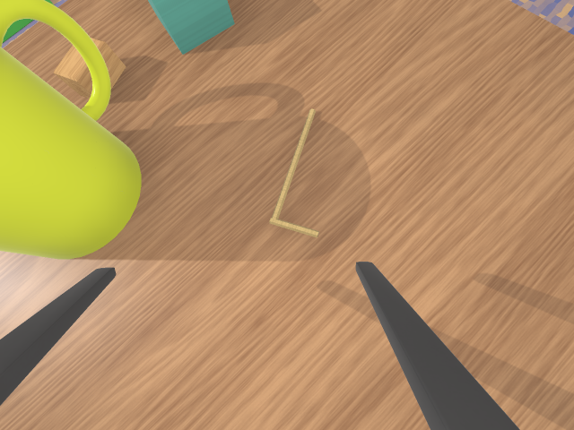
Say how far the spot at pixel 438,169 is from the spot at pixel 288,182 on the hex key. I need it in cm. 8.9 centimeters.
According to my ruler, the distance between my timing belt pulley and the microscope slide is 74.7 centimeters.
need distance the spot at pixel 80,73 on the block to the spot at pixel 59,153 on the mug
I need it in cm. 9.5 centimeters.
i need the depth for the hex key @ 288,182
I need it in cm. 17.7 centimeters.
